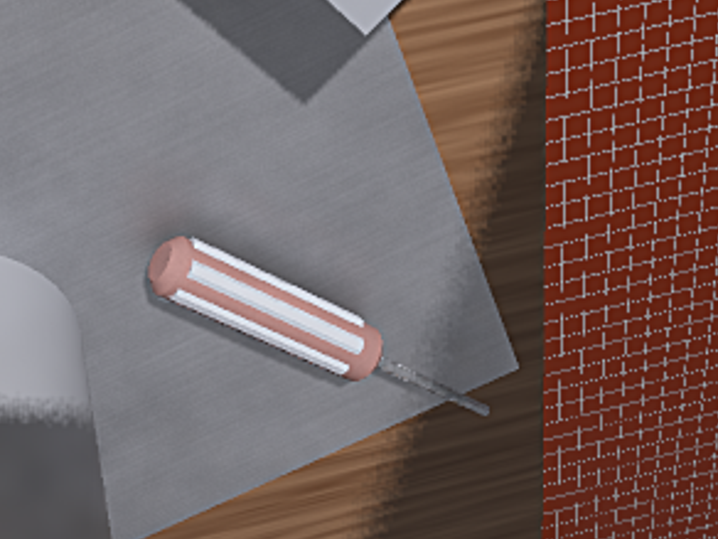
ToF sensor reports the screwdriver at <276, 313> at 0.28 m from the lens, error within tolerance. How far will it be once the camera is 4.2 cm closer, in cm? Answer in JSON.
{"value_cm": 23.8}
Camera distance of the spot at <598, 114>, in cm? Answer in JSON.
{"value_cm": 103.4}
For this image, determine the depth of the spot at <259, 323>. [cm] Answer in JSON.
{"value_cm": 28}
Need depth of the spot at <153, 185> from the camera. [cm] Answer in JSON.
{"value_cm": 26.9}
